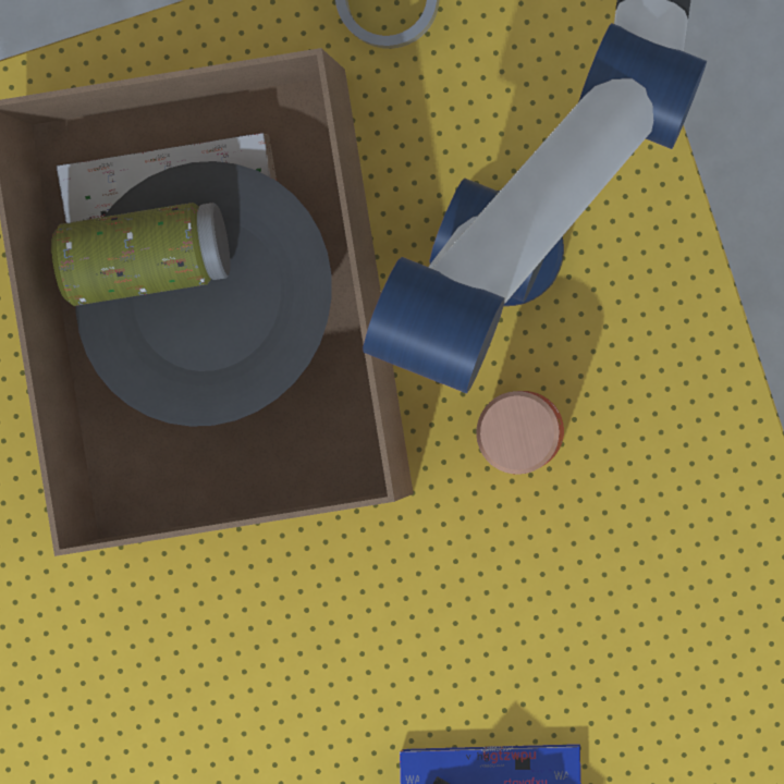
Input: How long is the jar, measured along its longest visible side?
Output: Approximately 0.5 ft
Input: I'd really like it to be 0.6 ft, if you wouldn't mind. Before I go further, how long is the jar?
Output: Approximately 0.5 ft
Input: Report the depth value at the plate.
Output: Approximately 8.6 ft
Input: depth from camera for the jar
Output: Approximately 8.4 ft
